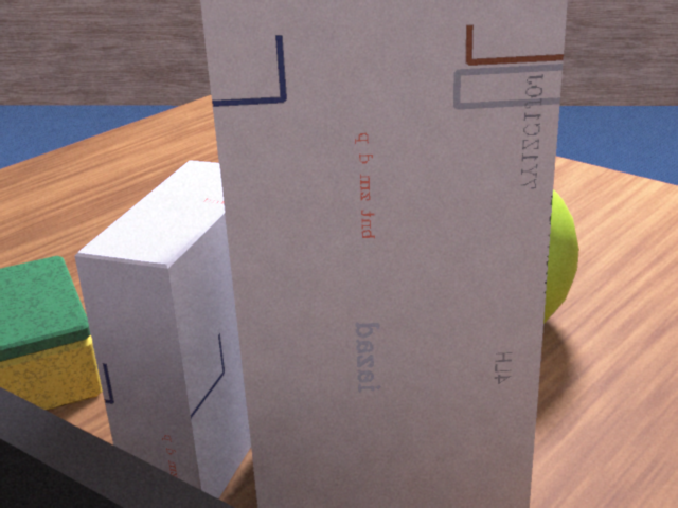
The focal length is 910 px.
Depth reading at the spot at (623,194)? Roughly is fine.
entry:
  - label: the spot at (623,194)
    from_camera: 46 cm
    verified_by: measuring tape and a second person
46 cm
